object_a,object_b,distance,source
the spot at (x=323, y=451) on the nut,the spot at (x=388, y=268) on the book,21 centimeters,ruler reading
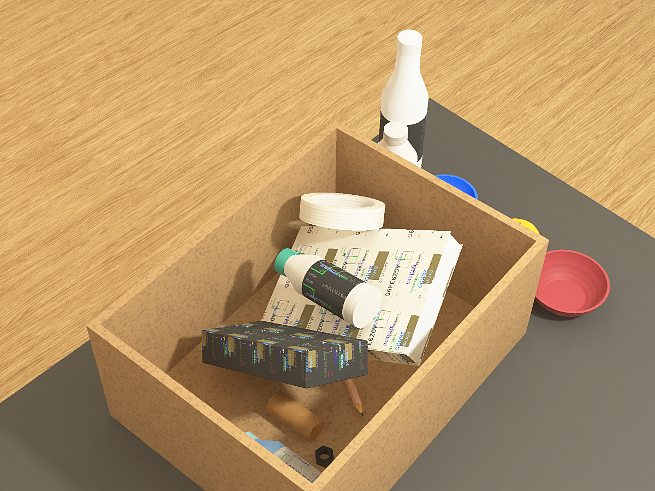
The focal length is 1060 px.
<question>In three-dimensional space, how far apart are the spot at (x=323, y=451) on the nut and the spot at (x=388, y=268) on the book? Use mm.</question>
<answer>From what you told me, 210 millimetres.</answer>
